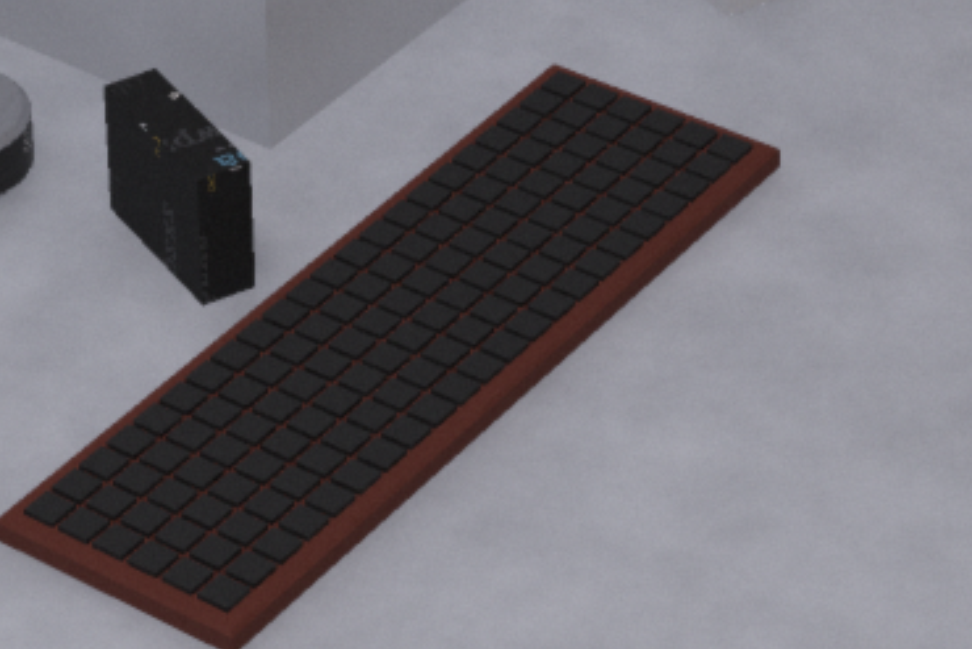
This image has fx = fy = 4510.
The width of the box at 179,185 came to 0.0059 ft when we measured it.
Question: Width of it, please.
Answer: That 0.0059 ft doesn't fit this picture. I'd estimate 0.3 ft.

